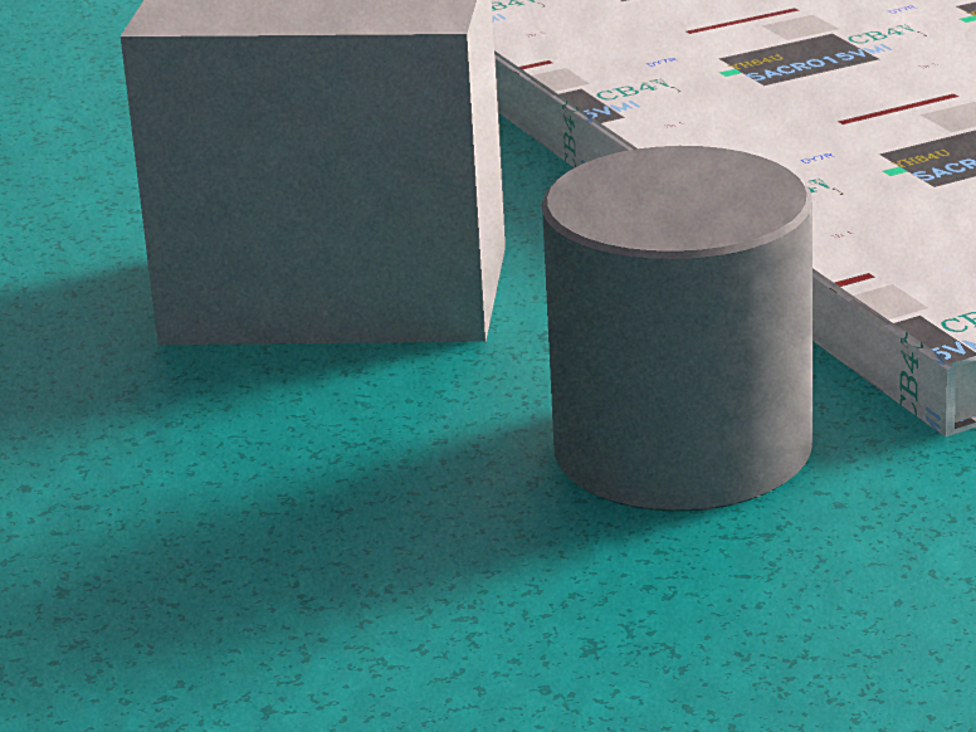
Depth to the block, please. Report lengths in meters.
Approx. 0.474 m
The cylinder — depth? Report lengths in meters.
Approx. 0.417 m
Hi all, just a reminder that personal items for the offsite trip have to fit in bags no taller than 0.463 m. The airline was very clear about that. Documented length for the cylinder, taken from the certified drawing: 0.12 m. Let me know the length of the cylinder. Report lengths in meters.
0.12 m
